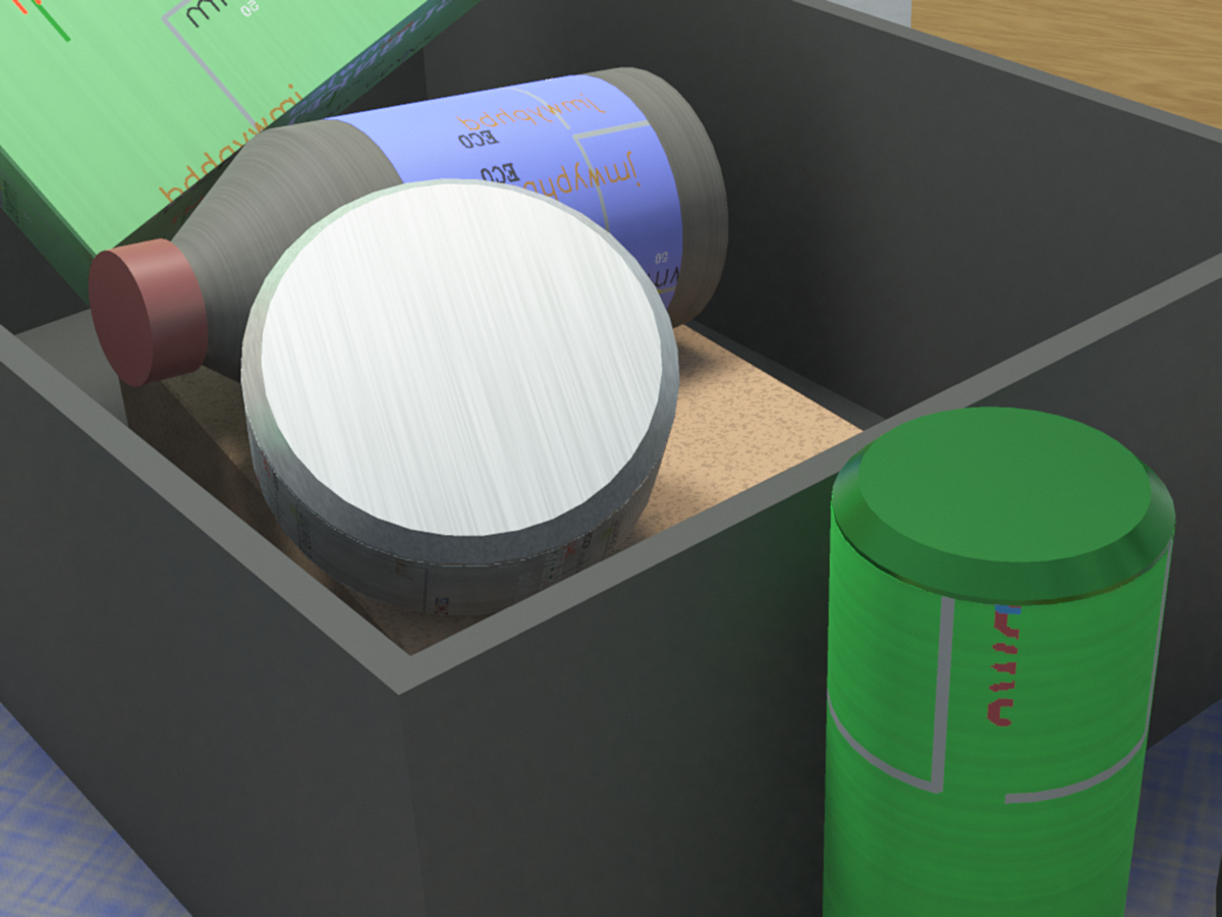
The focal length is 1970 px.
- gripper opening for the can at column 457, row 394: 83 mm
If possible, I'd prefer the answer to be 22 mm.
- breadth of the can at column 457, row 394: 83 mm
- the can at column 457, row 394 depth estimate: 375 mm
